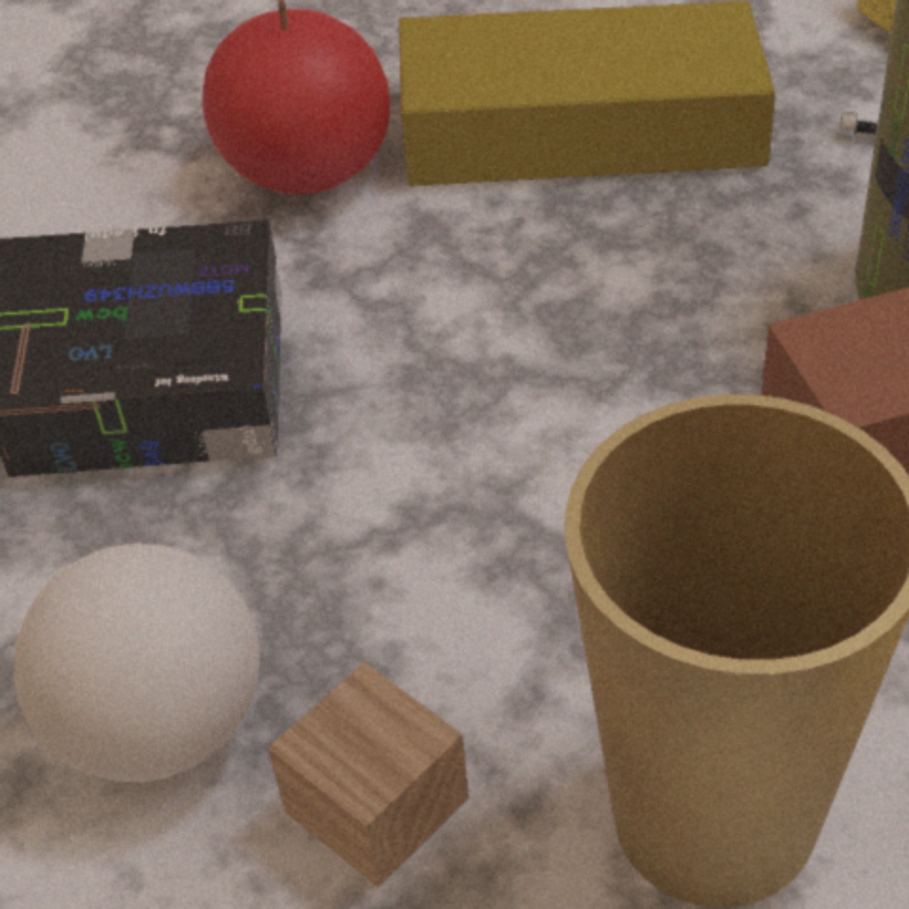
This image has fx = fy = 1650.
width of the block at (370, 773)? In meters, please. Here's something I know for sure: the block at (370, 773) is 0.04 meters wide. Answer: 0.04
